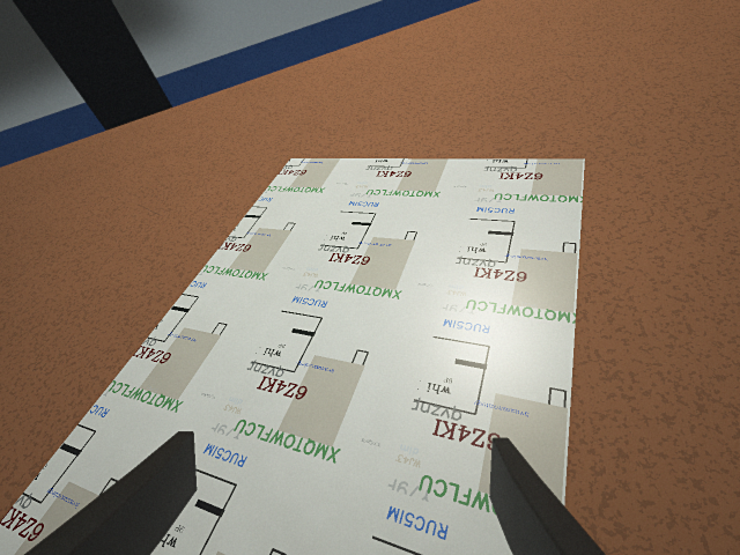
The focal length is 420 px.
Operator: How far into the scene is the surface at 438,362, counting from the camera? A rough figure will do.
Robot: about 18 cm
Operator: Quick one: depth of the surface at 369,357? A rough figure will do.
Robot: about 19 cm
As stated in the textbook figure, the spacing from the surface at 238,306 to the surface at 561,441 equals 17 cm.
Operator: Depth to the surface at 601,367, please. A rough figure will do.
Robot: about 17 cm
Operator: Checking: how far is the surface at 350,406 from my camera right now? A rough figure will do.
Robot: about 18 cm
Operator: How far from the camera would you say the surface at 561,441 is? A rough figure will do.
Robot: about 15 cm
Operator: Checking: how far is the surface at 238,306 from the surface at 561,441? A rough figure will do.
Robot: 17 cm
